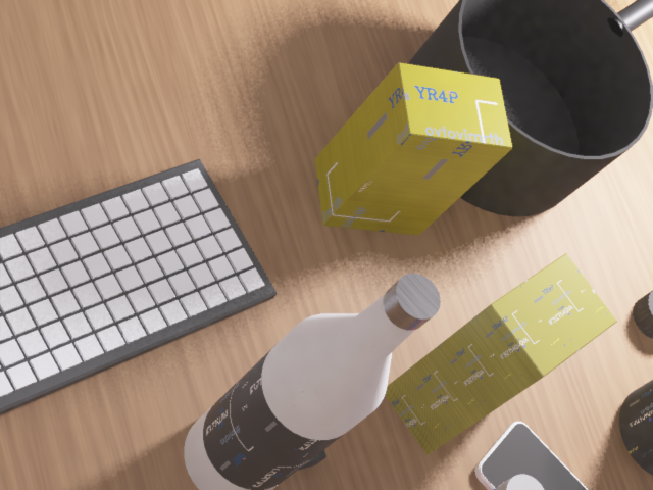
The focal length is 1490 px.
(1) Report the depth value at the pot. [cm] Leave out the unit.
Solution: 144.4
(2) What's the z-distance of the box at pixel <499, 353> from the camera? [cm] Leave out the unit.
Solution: 108.9
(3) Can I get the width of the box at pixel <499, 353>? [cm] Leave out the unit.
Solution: 6.3
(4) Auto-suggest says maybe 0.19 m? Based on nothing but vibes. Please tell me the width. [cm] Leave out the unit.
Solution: 6.3
